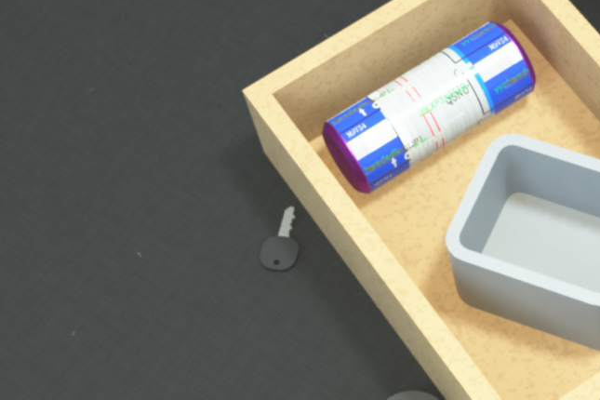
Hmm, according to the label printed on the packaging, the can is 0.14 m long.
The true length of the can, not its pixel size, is 0.14 m.
